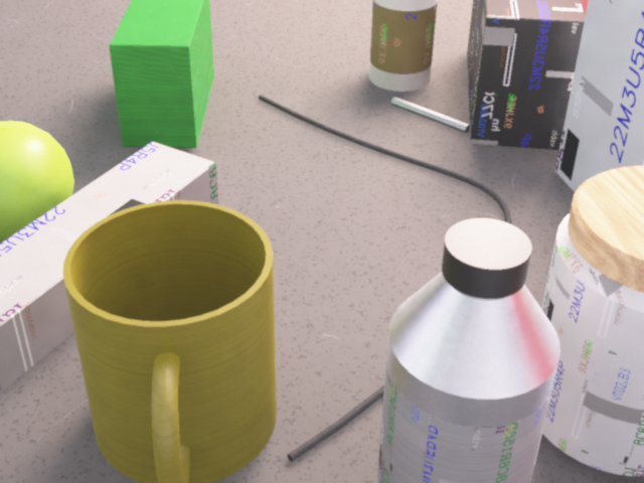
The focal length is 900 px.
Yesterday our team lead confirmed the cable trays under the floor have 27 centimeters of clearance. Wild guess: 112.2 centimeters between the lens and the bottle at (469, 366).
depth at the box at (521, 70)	61.8 centimeters
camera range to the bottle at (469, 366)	31.2 centimeters
